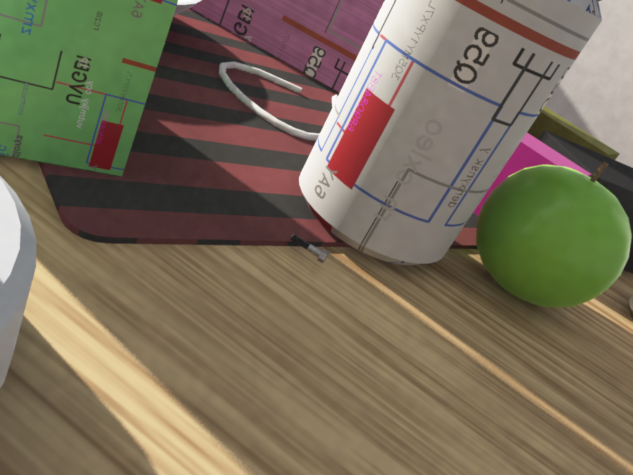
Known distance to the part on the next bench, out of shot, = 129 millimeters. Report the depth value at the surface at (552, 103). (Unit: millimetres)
3320
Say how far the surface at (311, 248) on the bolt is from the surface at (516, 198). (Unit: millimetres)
103
